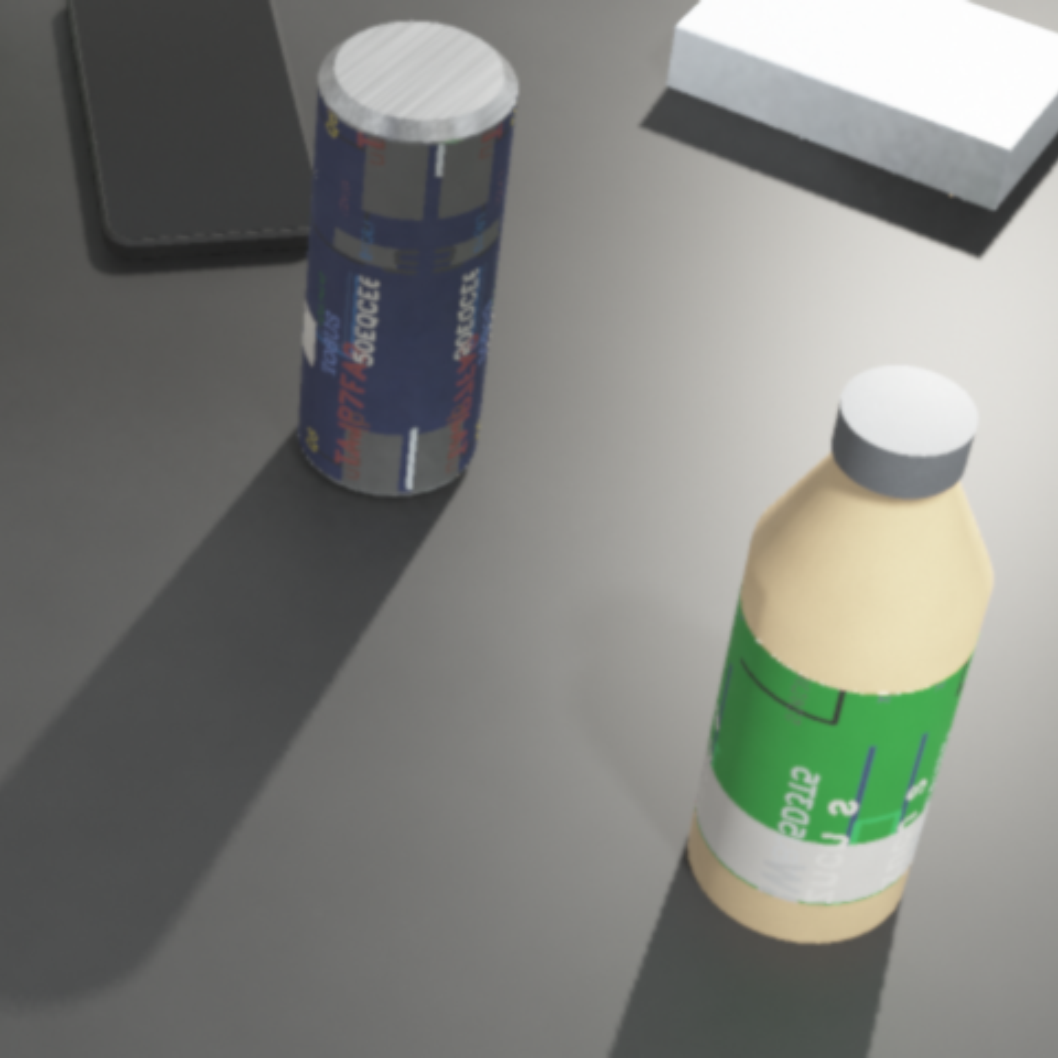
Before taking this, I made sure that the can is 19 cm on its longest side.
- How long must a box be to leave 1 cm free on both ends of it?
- It works out to 21 cm.
